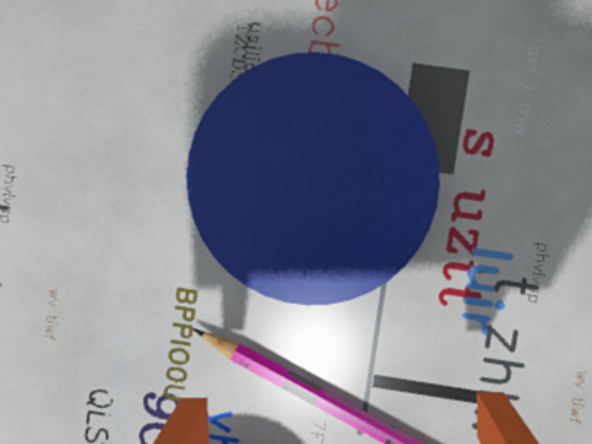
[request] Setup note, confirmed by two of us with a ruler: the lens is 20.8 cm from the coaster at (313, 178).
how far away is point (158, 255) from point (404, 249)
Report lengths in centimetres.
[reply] ~11.9 cm
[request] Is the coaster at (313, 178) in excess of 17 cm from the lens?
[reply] yes
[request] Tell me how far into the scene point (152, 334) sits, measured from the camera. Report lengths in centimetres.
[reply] ~23.5 cm
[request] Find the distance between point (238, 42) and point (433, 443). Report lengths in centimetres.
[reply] ~21.6 cm
